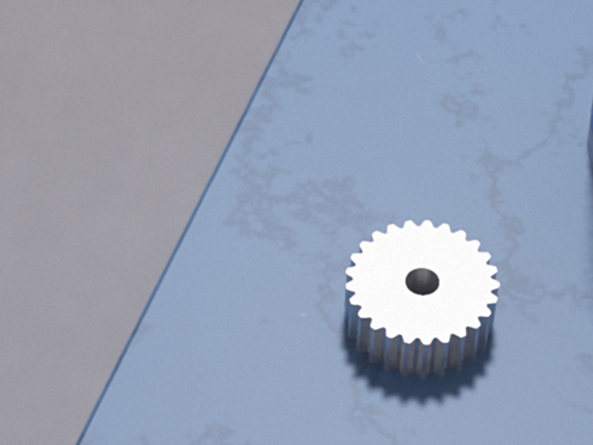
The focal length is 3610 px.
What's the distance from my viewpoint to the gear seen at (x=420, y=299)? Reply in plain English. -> Along the camera's viewing axis, the gear seen at (x=420, y=299) is 127 centimetres out.
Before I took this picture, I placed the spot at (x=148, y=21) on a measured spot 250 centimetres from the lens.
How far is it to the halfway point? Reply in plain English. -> Going by the figure you gave, it's 125 centimetres.
